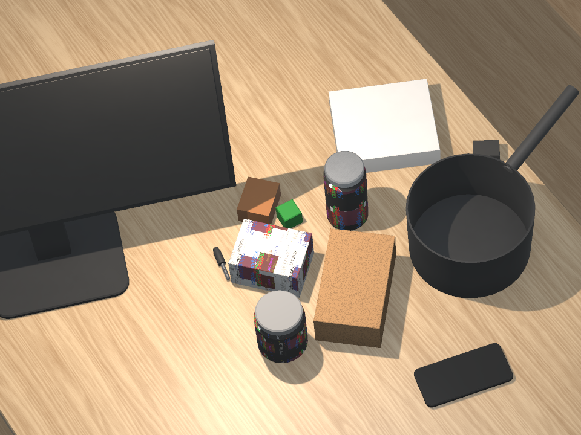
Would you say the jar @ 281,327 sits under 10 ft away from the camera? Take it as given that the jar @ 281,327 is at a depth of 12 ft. nope
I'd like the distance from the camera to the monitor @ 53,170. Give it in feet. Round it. 12
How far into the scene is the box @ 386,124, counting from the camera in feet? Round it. 13
